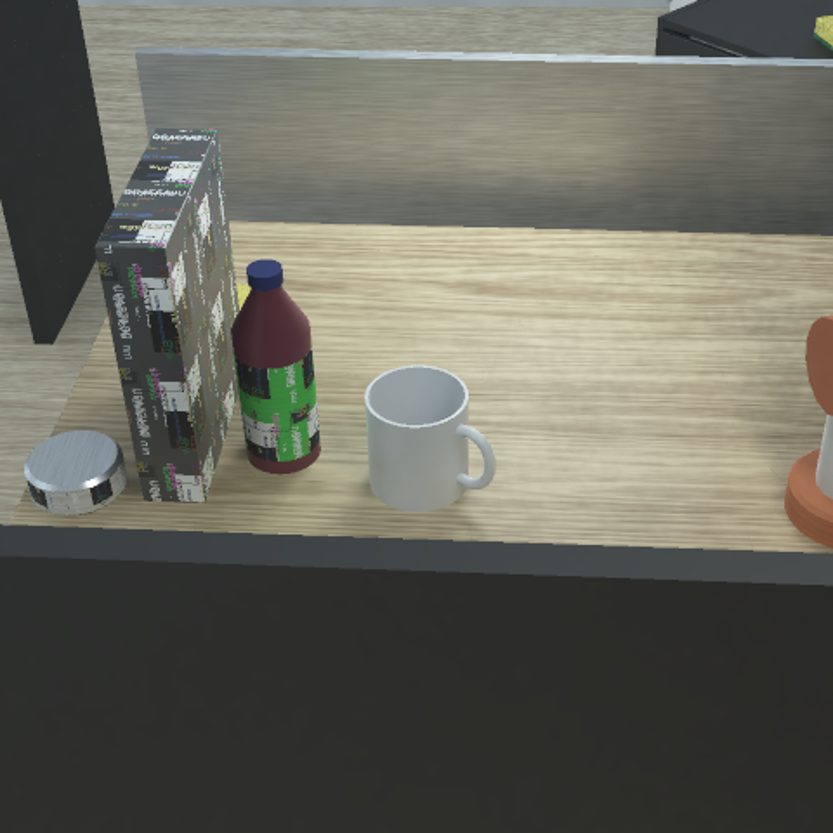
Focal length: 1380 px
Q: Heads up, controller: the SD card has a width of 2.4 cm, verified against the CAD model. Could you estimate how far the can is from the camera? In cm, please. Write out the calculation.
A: True size ≈ 8.1 cm
Endpoints: (28, 482), (123, 463)
Size in the image = √((123 - 28)² + (482 - 463)²) = 97 px
Distance = focal length × true size / size in the image = 1380 × 8.1 / 97 = 115.2 cm
